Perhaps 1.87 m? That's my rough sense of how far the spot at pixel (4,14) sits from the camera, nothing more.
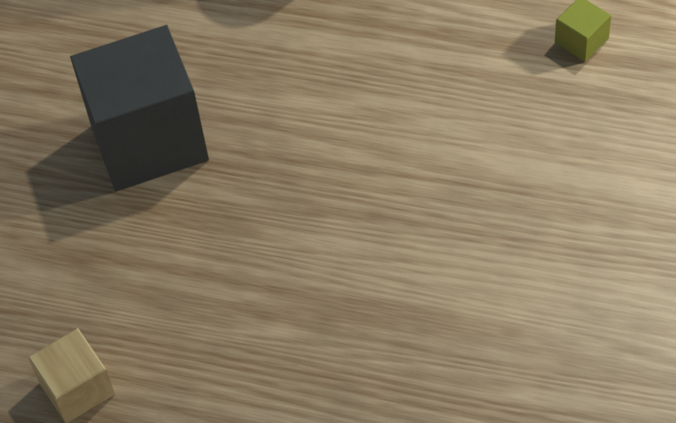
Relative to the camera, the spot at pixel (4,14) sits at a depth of 1.59 m.
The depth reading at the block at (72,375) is 1.35 m.
